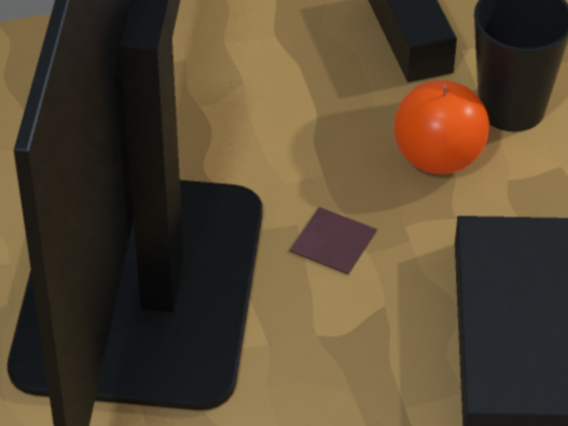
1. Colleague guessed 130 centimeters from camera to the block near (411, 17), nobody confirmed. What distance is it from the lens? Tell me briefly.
The camera sees the block near (411, 17) at a depth of 164.4 centimeters.
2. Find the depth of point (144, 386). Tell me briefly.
Relative to the camera, point (144, 386) sits at a depth of 142.6 centimeters.
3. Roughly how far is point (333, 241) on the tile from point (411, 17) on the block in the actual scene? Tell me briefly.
The distance from point (333, 241) on the tile to point (411, 17) on the block is 22.7 centimeters.
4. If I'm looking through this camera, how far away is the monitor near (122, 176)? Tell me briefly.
The distance between the lens and the monitor near (122, 176) is 134.1 centimeters.
